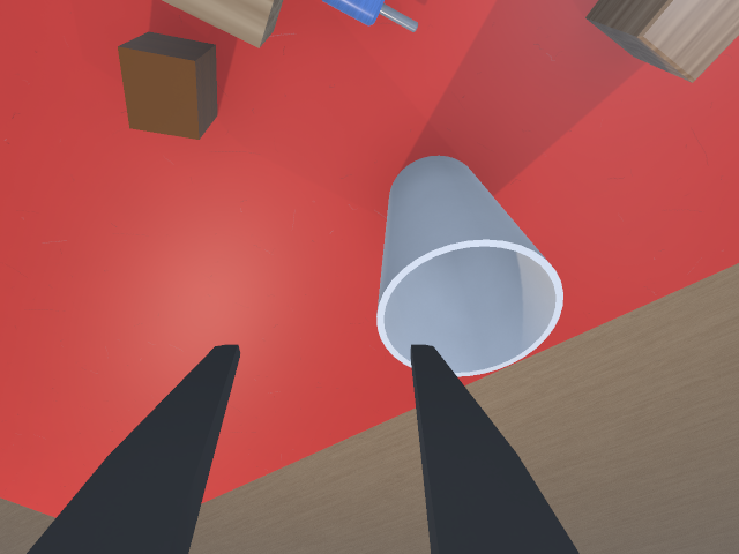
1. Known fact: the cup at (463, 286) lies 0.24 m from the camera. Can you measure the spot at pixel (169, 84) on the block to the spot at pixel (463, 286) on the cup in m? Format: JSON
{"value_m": 0.171}
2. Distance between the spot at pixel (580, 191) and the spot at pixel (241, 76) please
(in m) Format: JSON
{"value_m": 0.201}
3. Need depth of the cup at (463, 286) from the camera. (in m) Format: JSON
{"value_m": 0.24}
